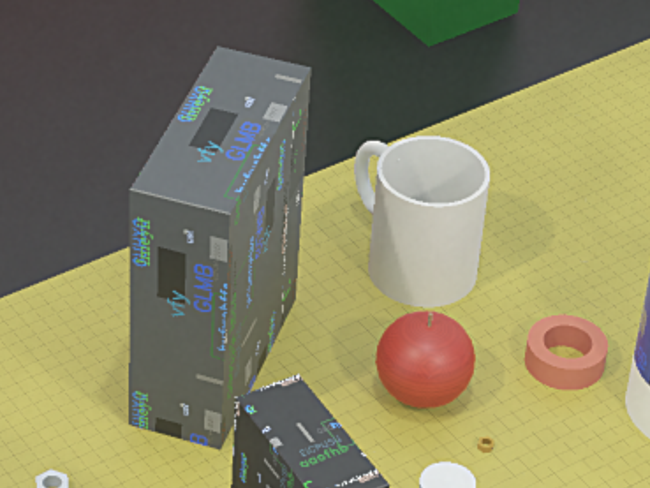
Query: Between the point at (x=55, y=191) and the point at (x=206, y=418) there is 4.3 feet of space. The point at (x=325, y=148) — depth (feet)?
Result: 9.4 feet.
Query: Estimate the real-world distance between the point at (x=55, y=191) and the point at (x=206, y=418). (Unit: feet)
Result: 4.3 feet.
